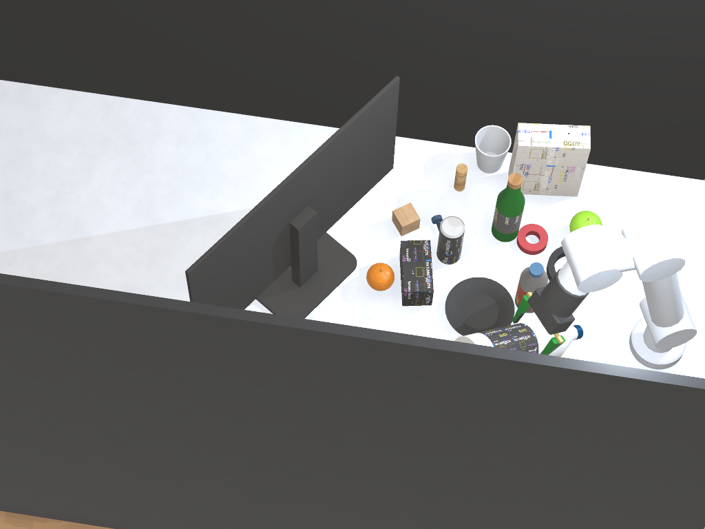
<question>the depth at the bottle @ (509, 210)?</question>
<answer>3.62 m</answer>
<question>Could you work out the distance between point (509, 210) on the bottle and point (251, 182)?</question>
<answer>0.59 m</answer>
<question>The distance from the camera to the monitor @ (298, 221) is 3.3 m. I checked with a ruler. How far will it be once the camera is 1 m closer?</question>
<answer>2.3 m</answer>
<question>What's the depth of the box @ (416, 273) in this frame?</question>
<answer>3.48 m</answer>
